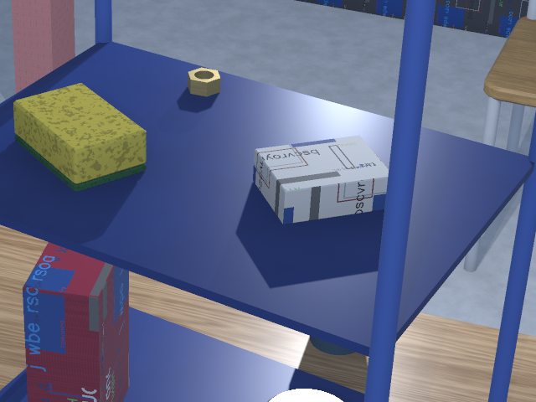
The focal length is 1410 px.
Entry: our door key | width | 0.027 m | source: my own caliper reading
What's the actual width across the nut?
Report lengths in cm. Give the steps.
Distance from the camera ≈ 119.5 cm
Edge pixels: (188, 82), (219, 82)
Size in the image = 219 − 188 = 31 px
Real size = distance from the camera × size in the image / focal length = 119.5 × 31 / 1410 = 2.6 cm
